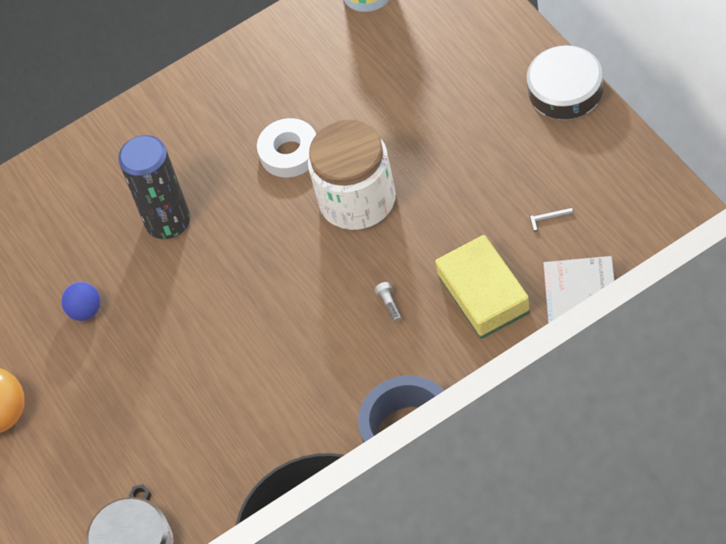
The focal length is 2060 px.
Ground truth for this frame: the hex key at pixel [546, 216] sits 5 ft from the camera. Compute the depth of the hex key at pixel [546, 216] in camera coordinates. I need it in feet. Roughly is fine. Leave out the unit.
5
